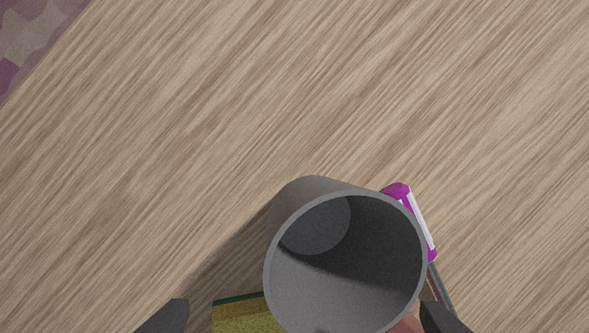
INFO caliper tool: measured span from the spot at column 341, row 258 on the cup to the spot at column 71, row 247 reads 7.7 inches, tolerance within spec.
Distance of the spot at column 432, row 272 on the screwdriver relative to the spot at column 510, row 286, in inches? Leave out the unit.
3.9

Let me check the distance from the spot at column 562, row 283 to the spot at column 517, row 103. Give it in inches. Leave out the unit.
7.3

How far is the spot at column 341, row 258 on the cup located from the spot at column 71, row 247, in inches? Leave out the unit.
7.7

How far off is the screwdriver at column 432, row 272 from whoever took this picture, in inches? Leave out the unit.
12.3

